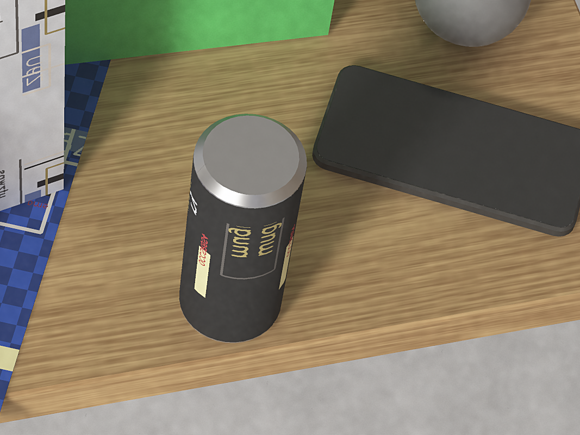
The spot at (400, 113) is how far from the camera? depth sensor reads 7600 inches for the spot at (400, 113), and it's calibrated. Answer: About 43.8 inches, going by the photo. Is 7600 inches a typo?
